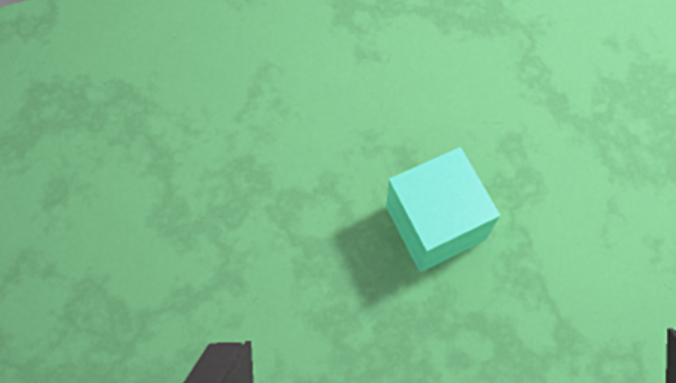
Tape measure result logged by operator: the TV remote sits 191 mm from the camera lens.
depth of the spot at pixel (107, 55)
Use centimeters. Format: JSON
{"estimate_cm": 42.5}
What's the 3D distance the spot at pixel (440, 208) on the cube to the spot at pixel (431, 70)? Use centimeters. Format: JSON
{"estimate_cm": 11.4}
